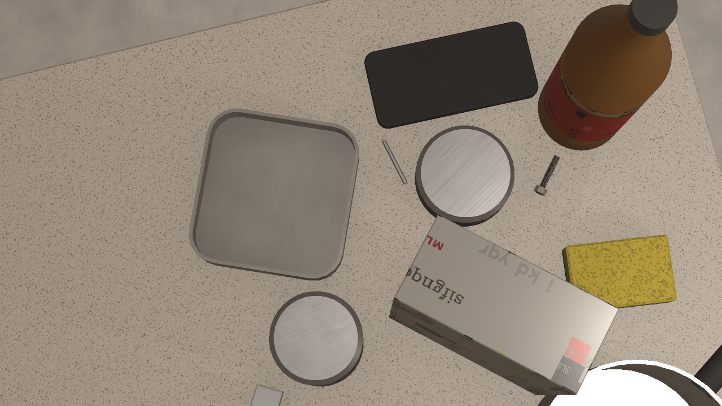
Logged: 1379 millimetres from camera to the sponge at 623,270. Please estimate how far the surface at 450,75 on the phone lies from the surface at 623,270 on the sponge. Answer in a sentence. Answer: Going straight from the surface at 450,75 on the phone to the surface at 623,270 on the sponge covers 289 millimetres.
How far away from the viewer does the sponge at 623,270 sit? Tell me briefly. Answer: The sponge at 623,270 sits 1379 millimetres from the camera.
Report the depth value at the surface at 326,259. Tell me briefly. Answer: The surface at 326,259 is at a depth of 1411 millimetres.
